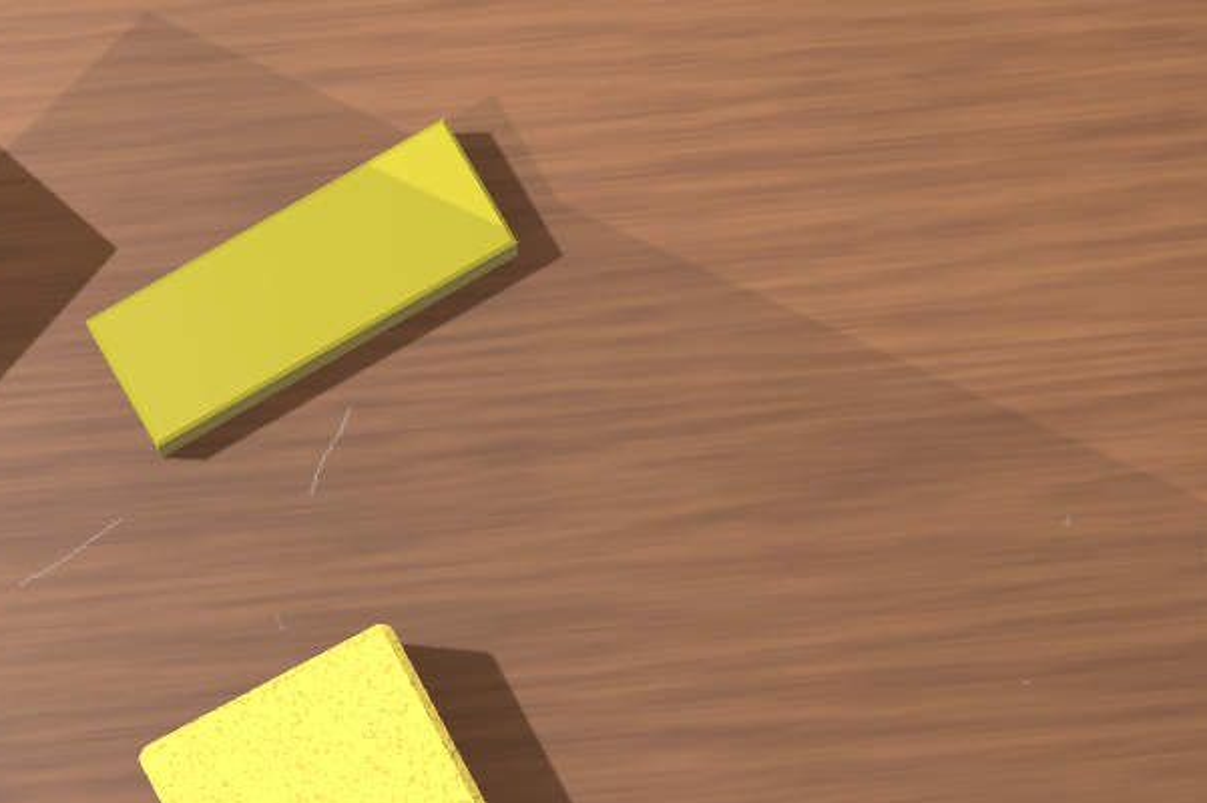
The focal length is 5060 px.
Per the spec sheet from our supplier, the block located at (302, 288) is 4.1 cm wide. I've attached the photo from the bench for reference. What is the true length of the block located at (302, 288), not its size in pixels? 10.9 cm
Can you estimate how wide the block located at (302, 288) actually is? 4.1 cm
